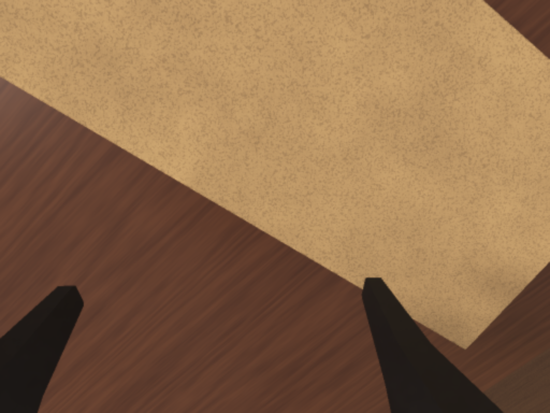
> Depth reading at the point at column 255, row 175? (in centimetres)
13.3 cm
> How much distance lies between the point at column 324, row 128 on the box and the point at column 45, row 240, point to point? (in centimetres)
19.5 cm
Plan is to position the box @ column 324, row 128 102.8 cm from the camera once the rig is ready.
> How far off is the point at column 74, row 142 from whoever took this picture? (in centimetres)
19 cm
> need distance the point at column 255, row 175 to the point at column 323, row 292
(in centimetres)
12.8 cm
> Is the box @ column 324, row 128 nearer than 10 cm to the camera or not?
No
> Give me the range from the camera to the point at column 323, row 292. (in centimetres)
22.7 cm
